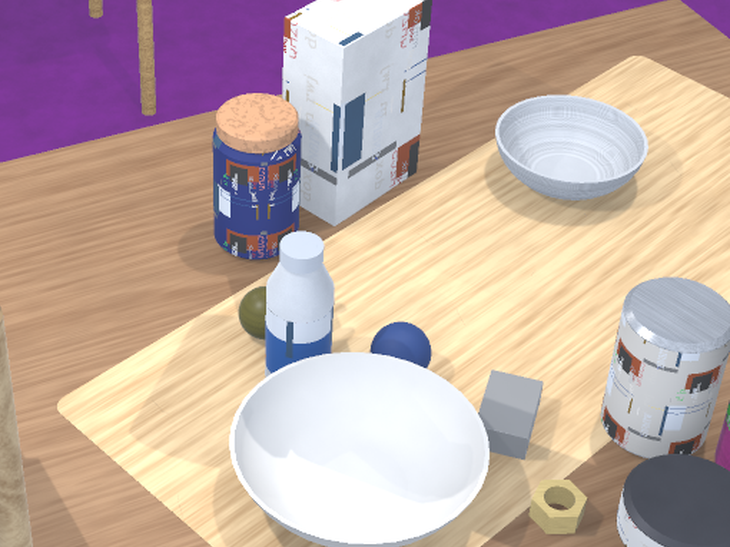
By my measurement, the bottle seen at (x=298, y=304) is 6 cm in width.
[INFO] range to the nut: 132 cm
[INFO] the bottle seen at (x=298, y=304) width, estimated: 6 cm
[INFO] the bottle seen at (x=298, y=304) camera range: 138 cm
